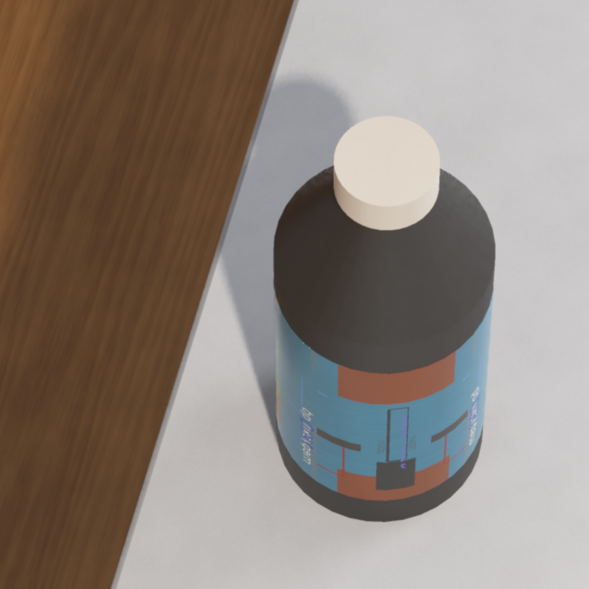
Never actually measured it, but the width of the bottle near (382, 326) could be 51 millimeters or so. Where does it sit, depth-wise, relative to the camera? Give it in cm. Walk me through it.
Real span ≈ 6.4 cm
Opposite edges: (274, 318), (490, 318)
Apparent span = 490 − 274 = 216 px
Focal length ≈ 4150 px
Depth = focal length × real span / apparent span = 4150 × 6.4 / 216 = 123.0 cm
